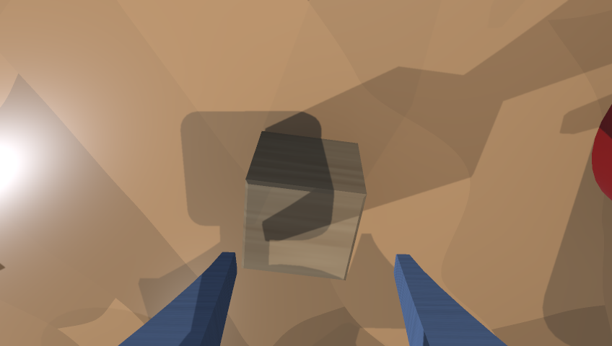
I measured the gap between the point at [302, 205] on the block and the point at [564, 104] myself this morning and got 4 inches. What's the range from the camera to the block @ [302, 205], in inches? Depth: 5 inches.
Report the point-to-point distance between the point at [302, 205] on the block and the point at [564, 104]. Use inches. I get 4 inches.
